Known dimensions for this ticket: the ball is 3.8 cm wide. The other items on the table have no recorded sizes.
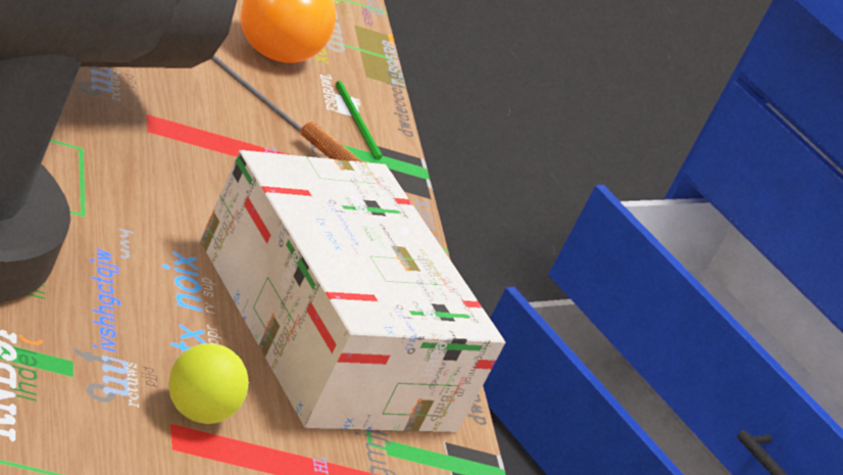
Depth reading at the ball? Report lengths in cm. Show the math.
True size ~ 3.8 cm (from the question)
Opposite edges: (180, 355), (236, 411)
Size in pixels = sqrt((236 - 180)**2 + (411 - 355)**2) = 79 px
Focal length ~ 2400 px
Depth = focal length * true size / size in pixels = 2400 * 3.8 / 79 = 115.4 cm
